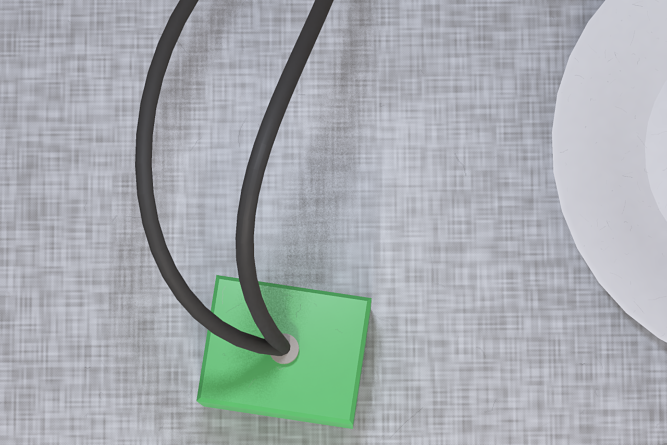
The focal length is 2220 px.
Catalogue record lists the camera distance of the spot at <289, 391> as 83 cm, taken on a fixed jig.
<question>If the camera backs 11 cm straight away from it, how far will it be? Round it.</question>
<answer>94 cm.</answer>
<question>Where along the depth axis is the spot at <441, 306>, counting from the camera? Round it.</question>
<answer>Roughly 88 cm.</answer>
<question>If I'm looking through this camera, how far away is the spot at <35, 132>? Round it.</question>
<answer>Roughly 89 cm.</answer>
